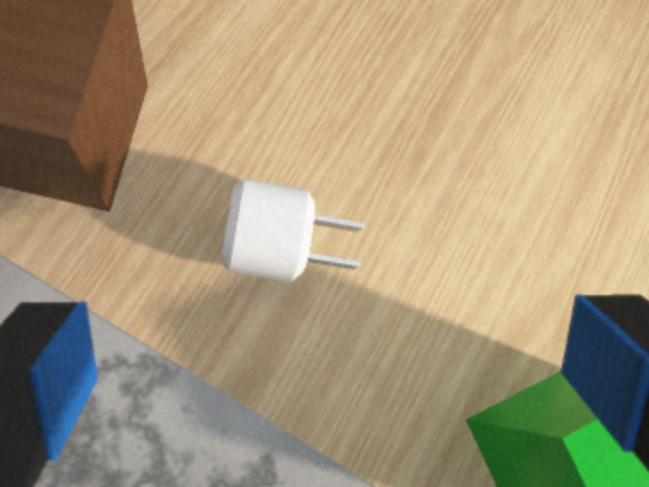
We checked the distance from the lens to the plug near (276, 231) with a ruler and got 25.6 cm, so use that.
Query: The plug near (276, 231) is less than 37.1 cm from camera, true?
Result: yes
